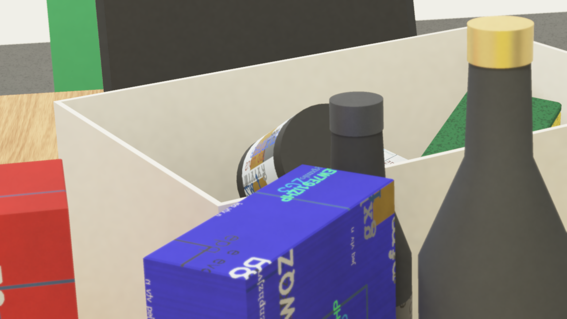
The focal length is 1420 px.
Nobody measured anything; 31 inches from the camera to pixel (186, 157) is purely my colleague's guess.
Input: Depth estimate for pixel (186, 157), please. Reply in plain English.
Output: Along the camera's viewing axis, pixel (186, 157) is 42.8 inches out.
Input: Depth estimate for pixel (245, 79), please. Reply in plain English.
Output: Pixel (245, 79) has a depth from the camera of 43.1 inches.
